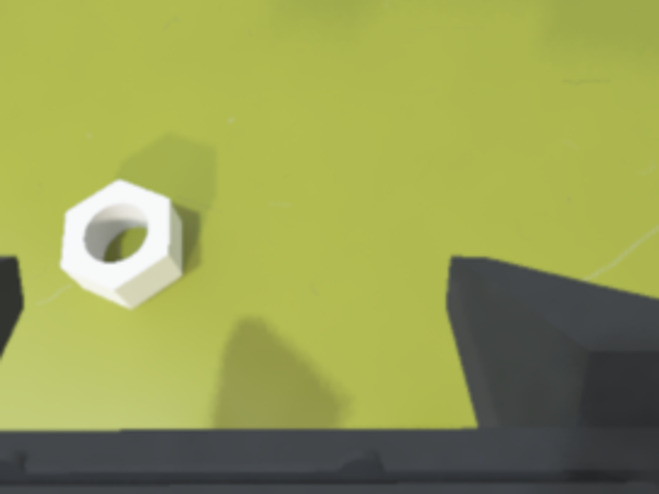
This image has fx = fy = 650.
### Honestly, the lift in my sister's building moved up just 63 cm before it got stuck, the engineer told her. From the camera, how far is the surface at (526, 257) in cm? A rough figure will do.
20

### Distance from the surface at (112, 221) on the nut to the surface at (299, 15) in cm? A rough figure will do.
11

